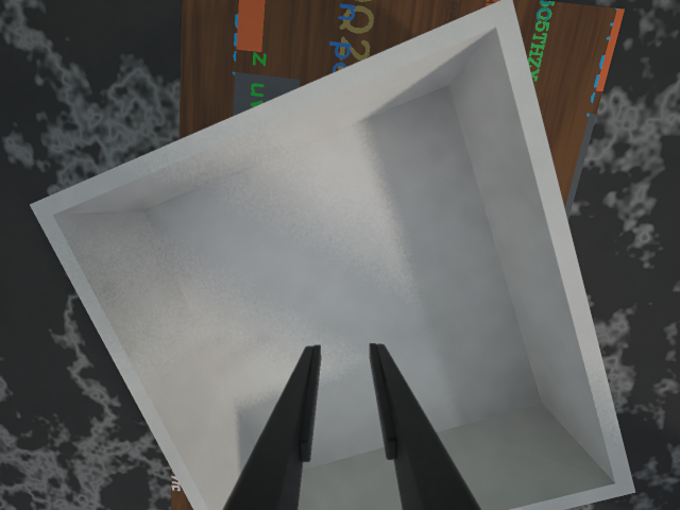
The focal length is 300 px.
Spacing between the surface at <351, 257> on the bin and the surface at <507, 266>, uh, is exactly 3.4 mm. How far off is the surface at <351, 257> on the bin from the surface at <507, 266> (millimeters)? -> That 3.4 mm doesn't fit this picture. I'd estimate 80 mm.
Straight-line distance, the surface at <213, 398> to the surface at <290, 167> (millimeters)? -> Around 133 mm
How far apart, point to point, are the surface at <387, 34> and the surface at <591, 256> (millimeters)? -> Around 156 mm
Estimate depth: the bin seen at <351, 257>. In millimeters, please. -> Around 165 mm
